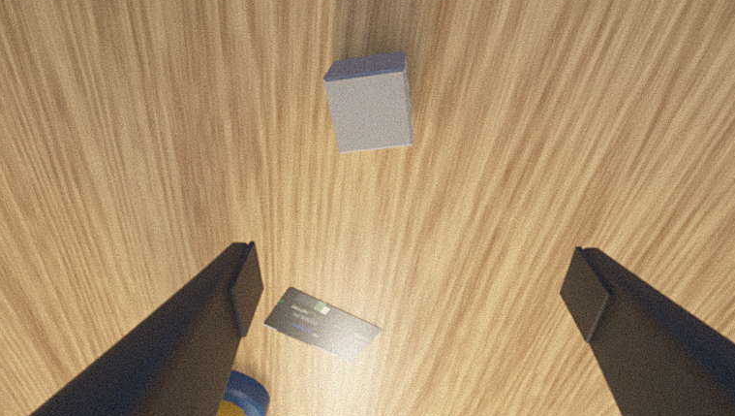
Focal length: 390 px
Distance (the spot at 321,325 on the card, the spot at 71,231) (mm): 196
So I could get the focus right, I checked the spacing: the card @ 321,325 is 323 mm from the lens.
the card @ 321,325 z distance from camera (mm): 323
